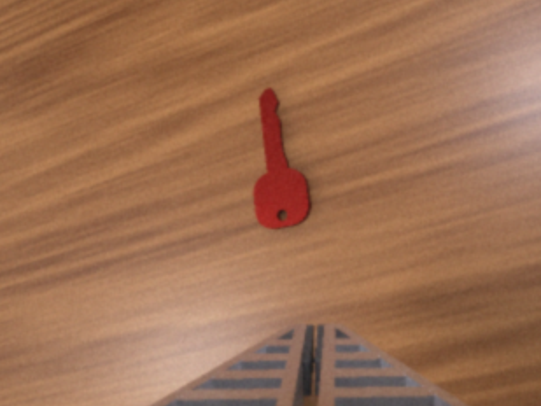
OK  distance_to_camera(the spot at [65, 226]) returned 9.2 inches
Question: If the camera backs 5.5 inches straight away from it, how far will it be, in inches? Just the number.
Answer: 14.7

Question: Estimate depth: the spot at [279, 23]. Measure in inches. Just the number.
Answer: 7.8

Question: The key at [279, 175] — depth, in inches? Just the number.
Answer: 7.3

